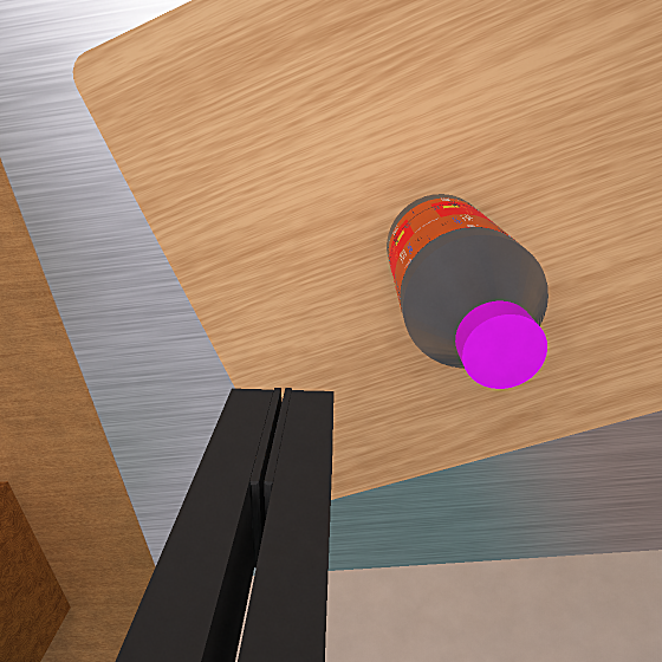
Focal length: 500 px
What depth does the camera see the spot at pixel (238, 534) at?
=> 8.4 cm
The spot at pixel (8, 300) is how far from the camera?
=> 121.5 cm
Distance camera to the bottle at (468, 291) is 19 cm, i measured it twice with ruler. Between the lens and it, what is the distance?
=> 19 cm
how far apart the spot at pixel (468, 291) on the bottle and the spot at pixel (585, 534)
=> 32.1 cm
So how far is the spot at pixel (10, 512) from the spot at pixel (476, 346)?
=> 164.9 cm
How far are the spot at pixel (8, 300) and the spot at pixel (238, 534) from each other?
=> 134.3 cm
